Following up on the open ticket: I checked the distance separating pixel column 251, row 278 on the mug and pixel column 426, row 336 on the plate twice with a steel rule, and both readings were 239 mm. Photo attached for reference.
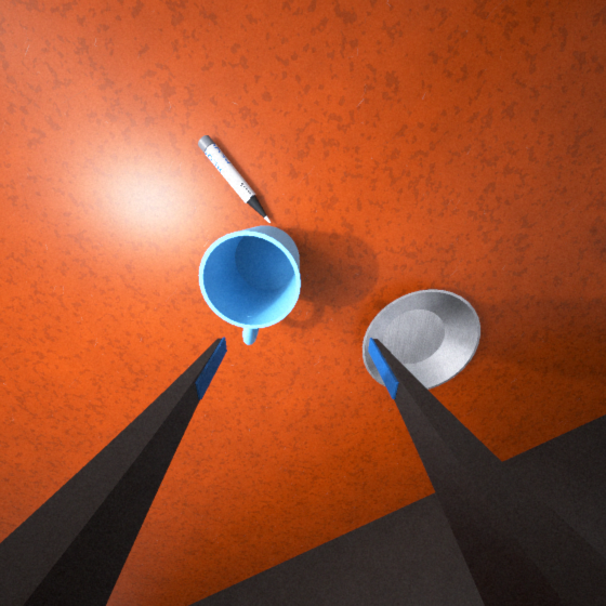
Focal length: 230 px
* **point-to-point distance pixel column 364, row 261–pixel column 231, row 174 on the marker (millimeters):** 168
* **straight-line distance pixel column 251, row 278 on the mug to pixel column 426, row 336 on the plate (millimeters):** 239
